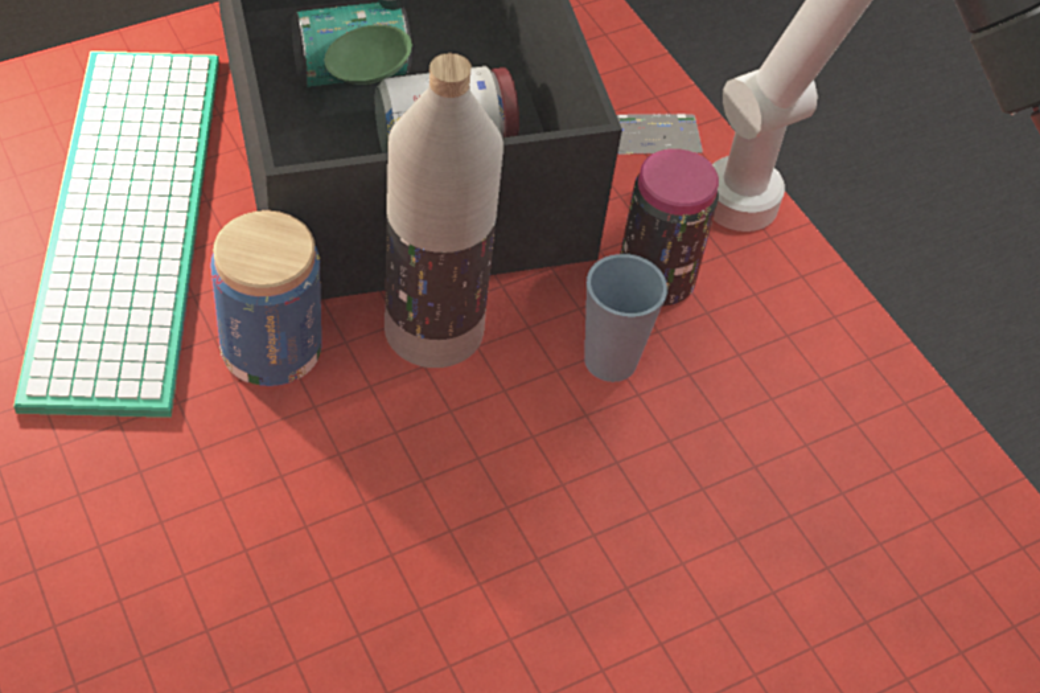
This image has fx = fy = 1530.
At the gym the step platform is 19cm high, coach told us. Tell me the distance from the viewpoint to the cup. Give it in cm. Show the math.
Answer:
Physical size ≈ 10.9 cm
Opposite edges: (591, 372), (638, 257)
Apparent size = sqrt((638 - 591)^2 + (372 - 257)^2) = 124 px
Distance from the camera = focal length * physical size / apparent size = 1530 * 10.9 / 124 = 134.5 cm
